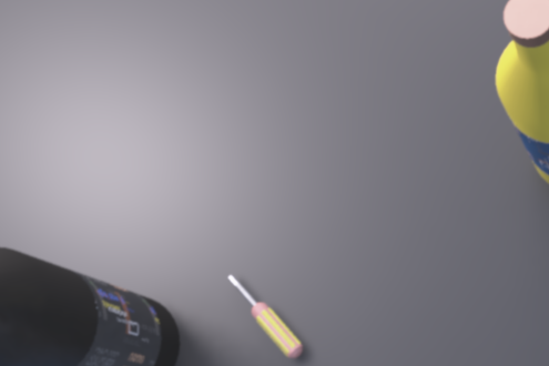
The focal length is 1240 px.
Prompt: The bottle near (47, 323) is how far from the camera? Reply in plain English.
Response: The bottle near (47, 323) has a depth from the camera of 869 mm.

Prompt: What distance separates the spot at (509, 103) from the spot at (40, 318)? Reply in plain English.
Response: As the crow flies, the spot at (509, 103) to the spot at (40, 318) is 355 mm.

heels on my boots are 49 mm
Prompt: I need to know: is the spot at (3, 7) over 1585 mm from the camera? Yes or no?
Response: No

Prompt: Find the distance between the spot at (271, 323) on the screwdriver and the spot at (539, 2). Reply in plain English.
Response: The 3D distance between the spot at (271, 323) on the screwdriver and the spot at (539, 2) comes to 416 mm.

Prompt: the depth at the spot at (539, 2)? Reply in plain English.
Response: The depth at the spot at (539, 2) is 730 mm.

